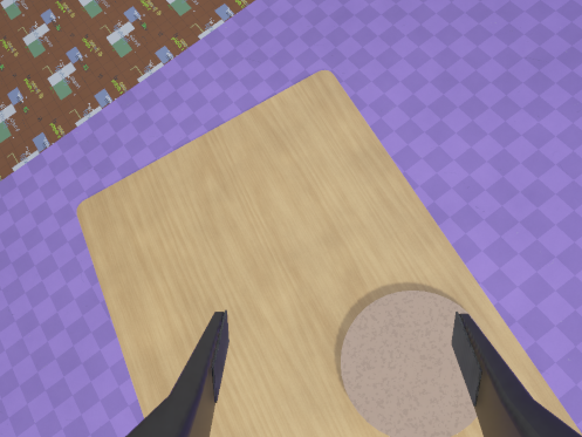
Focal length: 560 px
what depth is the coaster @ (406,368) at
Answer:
Approximately 33 centimetres.
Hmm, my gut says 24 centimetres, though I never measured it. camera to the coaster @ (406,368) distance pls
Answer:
Approximately 33 centimetres.
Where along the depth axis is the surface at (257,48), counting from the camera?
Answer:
Approximately 45.8 centimetres.
